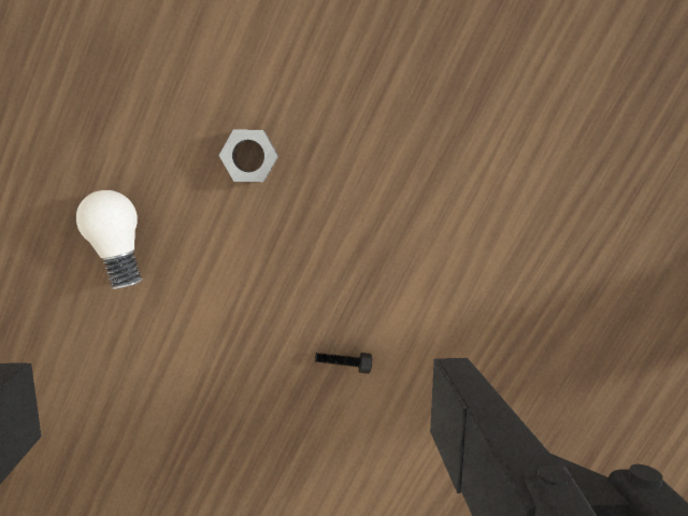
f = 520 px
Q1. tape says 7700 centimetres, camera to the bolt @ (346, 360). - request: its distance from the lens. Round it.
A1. Roughly 29 centimetres. The 7700 centimetres figure must have the wrong number or unit.

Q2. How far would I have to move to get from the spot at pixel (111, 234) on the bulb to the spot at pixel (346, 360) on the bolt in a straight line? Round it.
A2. It's about 14 centimetres.

